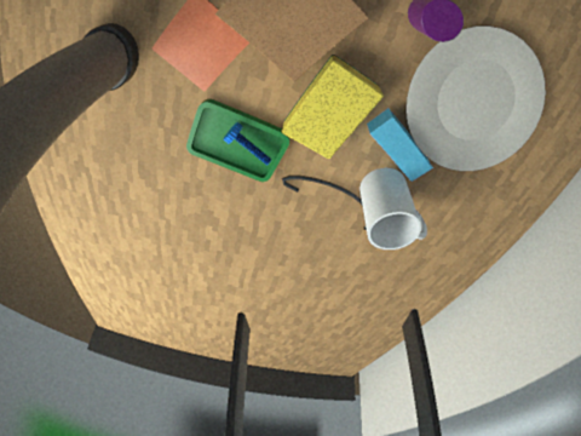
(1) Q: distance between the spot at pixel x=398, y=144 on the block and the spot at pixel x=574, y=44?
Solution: roughly 12.2in
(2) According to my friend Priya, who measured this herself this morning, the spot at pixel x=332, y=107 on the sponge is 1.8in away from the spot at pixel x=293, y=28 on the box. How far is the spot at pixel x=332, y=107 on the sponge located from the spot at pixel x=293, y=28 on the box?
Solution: No need to estimate: it's 1.8in.
